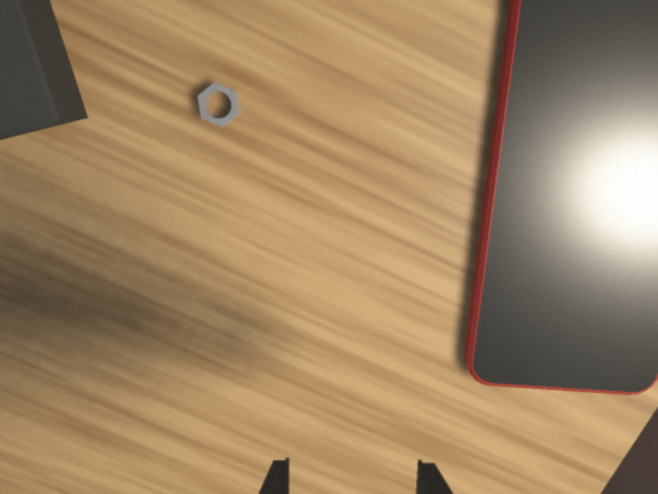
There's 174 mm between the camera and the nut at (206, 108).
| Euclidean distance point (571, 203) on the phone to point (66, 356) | 161 mm |
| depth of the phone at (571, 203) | 178 mm |
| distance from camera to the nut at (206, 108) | 174 mm |
